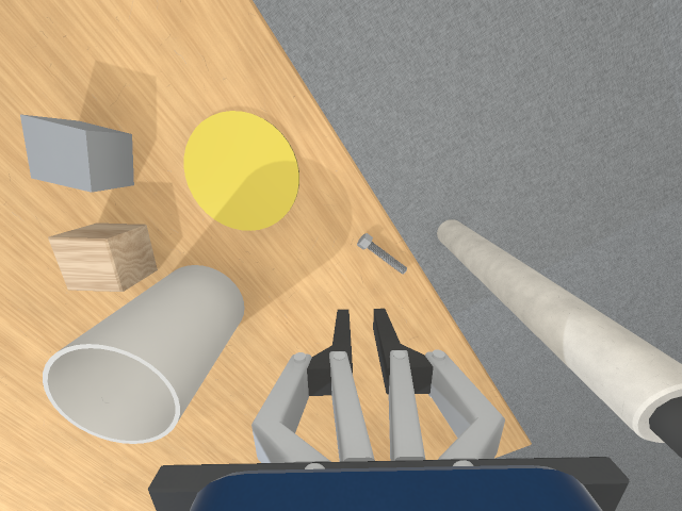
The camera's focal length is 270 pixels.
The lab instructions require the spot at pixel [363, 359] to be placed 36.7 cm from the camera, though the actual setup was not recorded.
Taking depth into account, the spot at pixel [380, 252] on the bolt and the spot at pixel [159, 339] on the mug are 17.6 cm apart.
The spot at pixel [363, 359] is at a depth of 29.7 cm.
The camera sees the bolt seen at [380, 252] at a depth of 24.2 cm.
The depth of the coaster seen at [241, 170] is 22.4 cm.
